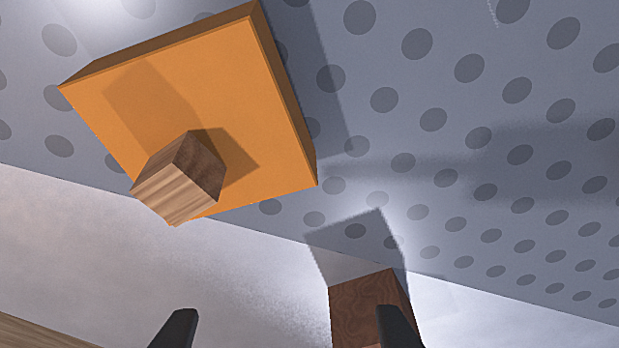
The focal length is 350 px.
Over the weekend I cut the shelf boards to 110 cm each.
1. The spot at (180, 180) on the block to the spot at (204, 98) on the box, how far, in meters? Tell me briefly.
The distance is about 0.029 meters.
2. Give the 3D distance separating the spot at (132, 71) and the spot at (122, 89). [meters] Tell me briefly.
Roughly 0.008 meters in a straight line.
